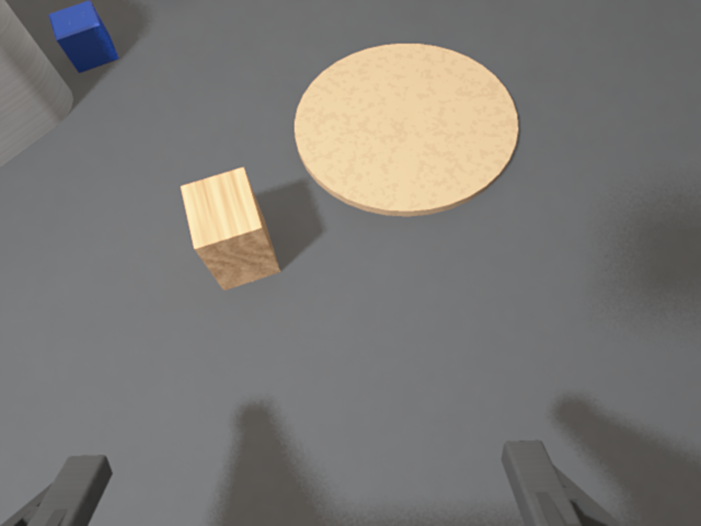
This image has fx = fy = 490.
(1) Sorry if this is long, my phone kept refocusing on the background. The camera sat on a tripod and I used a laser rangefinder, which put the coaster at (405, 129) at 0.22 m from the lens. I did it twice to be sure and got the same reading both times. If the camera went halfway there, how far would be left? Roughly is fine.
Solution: 0.11 m
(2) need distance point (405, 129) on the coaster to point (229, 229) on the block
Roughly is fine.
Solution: 0.1 m
